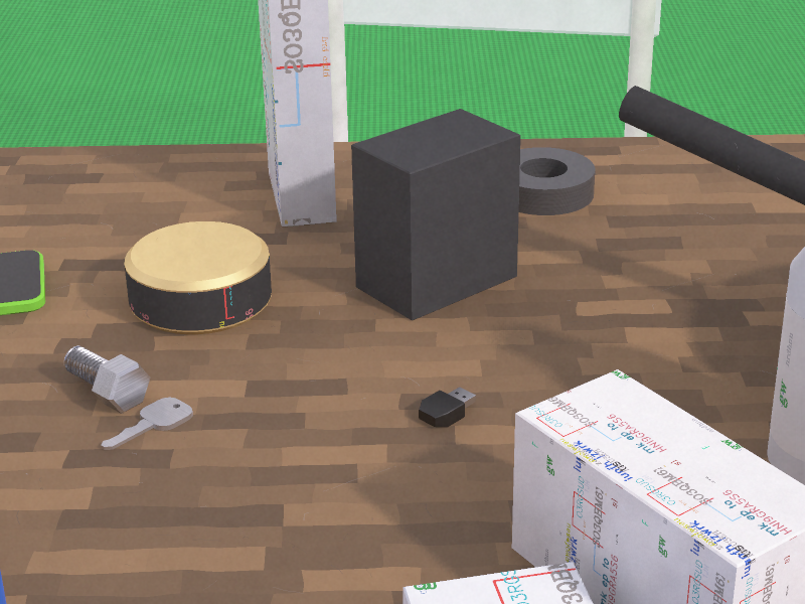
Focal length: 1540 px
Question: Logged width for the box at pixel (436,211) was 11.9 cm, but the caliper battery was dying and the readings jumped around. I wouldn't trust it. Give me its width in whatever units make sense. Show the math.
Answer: Depth ≈ 91.5 cm
Edge pixels: (353, 217), (518, 212)
Apparent size = √((518 − 353)² + (217 − 212)²) = 165 px
Actual size = depth × apparent size ÷ focal length = 91.5 × 165 ÷ 1540 = 9.8 cm
